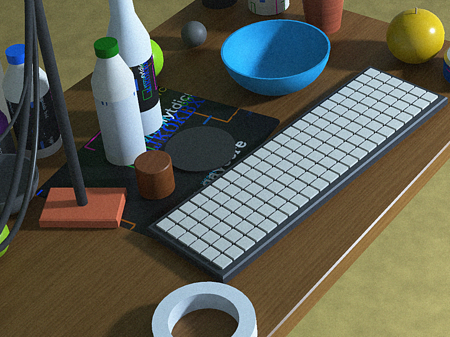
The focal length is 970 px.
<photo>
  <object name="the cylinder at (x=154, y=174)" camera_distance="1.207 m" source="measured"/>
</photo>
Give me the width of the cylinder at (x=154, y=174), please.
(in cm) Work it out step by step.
Depth = 120.7 cm (given)
Edge pixels: (136, 177), (172, 172)
Apparent span = sqrt((172 - 136)**2 + (177 - 172)**2) = 36 px
True span = depth * apparent span / focal length = 120.7 * 36 / 970 = 4.5 cm
